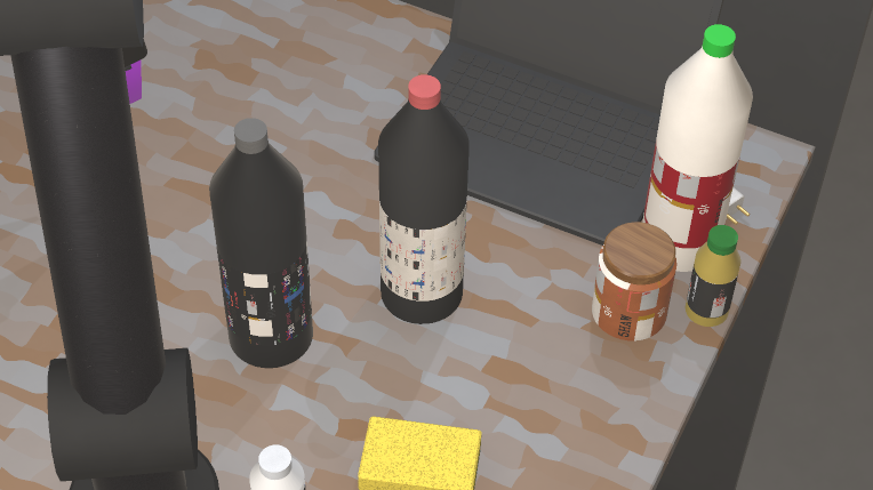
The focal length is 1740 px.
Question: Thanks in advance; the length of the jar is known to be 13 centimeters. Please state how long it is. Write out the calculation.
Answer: Physical span ≈ 13.0 cm (given)
Answer: 13.0 cm
